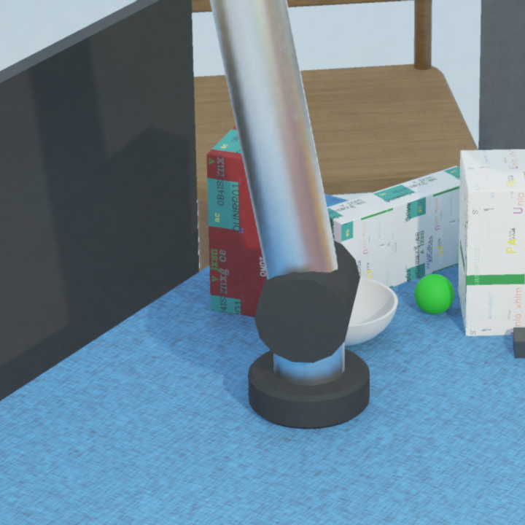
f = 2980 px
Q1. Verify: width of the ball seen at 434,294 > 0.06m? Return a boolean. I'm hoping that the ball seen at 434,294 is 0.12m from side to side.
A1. false

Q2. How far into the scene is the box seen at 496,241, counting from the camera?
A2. approx. 2.87m

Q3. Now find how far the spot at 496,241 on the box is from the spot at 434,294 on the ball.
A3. approx. 0.1m

